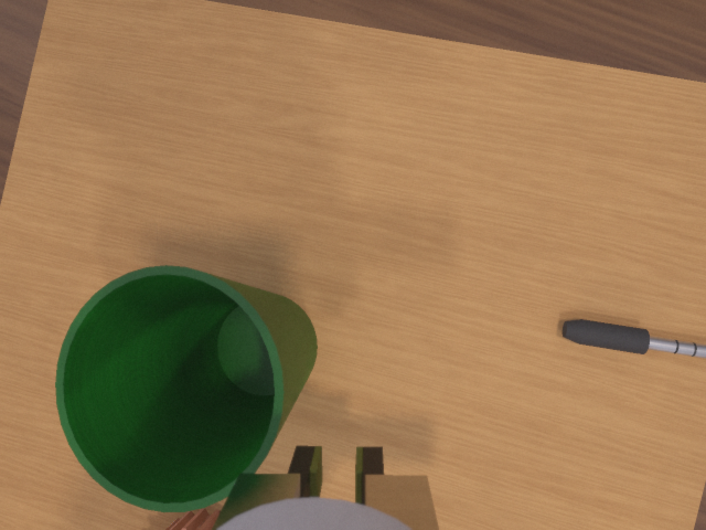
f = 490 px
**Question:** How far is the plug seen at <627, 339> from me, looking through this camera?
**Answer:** Around 22.2 centimetres.

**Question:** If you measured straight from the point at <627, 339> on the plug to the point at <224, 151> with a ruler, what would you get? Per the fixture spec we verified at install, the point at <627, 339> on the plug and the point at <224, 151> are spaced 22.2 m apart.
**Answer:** Roughly 22.2 centimetres. The 22.2 m figure must have the wrong number or unit.

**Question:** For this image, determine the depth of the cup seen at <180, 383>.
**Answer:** Around 22.4 centimetres.

